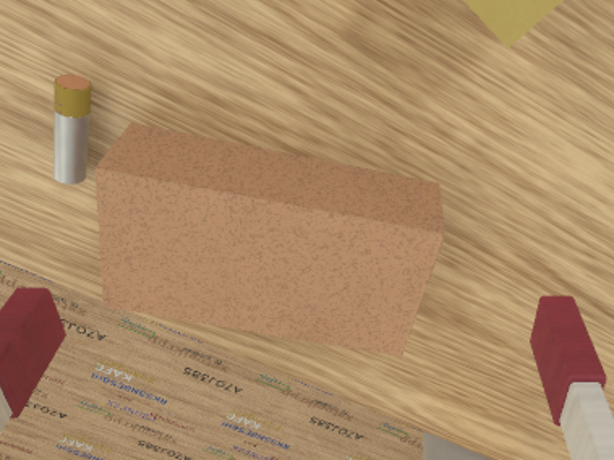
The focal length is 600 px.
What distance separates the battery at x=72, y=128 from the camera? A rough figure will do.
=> 27 centimetres
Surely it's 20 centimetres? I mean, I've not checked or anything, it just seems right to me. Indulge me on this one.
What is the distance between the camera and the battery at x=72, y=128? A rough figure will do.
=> 27 centimetres
